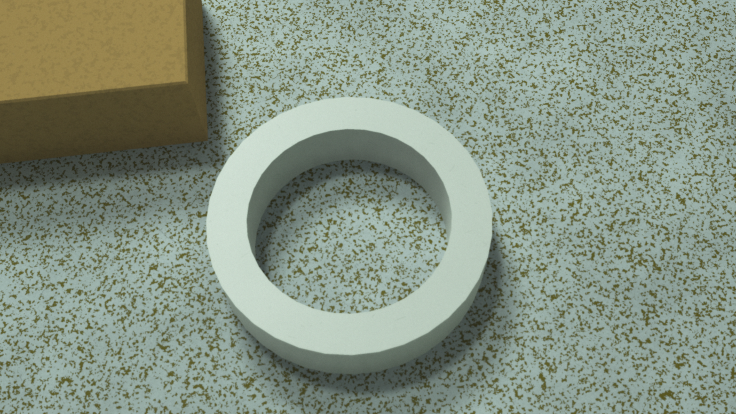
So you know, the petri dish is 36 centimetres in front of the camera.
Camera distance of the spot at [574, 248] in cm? 34 centimetres
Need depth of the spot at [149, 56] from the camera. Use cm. 33.2 centimetres
